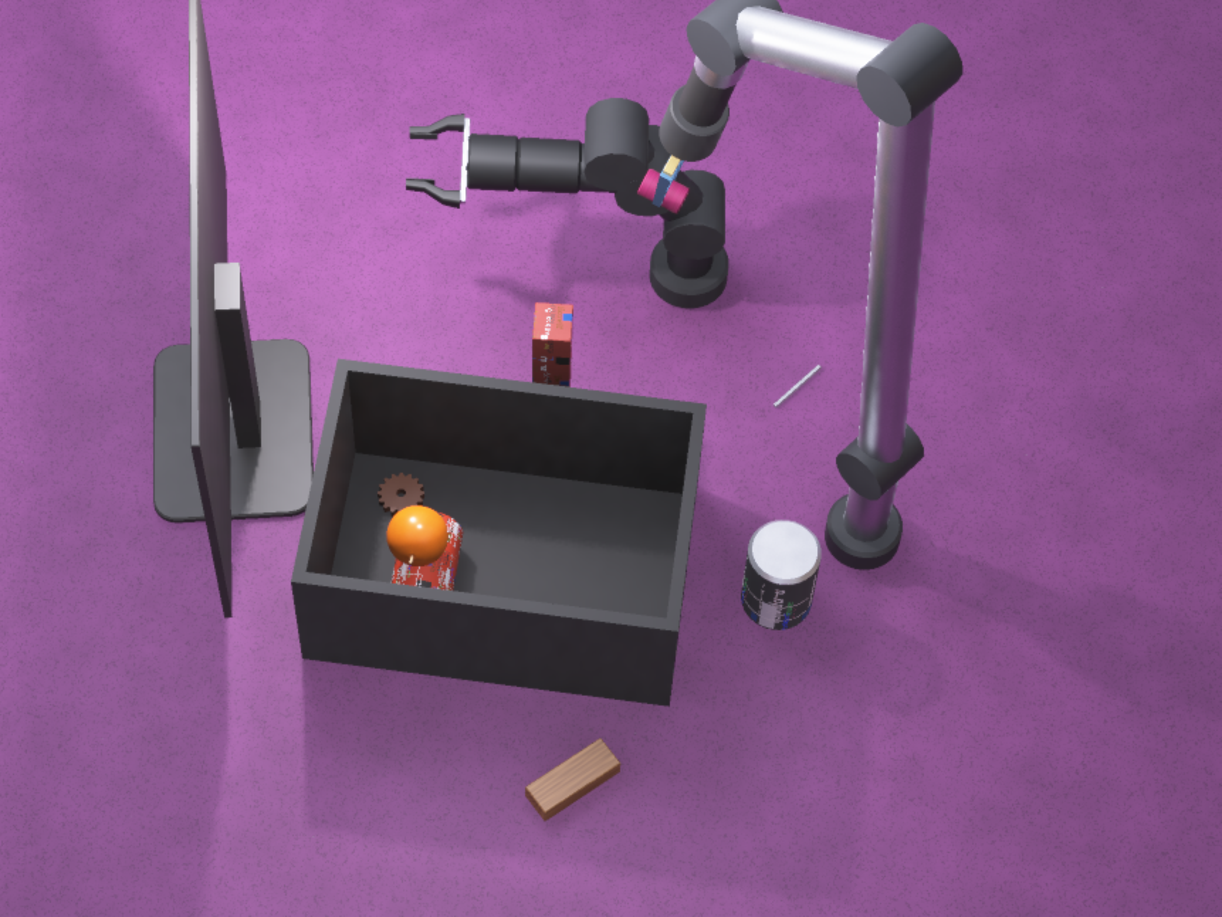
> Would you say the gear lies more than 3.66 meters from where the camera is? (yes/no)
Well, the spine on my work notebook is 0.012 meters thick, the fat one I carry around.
no
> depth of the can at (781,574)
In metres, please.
2.78 meters
